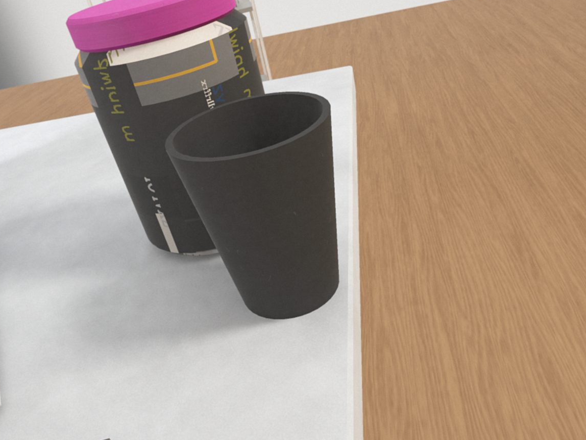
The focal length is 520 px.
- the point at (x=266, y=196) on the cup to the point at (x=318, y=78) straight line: 36.2 cm
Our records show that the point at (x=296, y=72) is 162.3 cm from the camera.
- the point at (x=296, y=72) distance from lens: 162.3 cm
